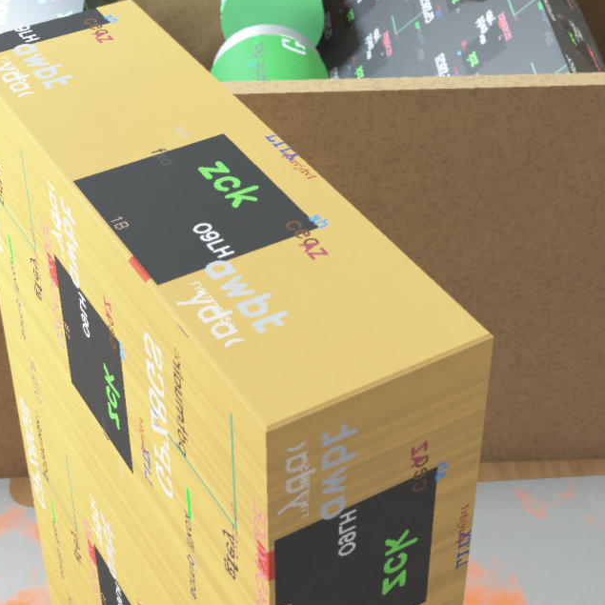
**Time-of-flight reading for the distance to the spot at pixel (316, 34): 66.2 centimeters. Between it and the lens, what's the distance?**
66.2 centimeters

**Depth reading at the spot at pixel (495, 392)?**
~55.2 centimeters

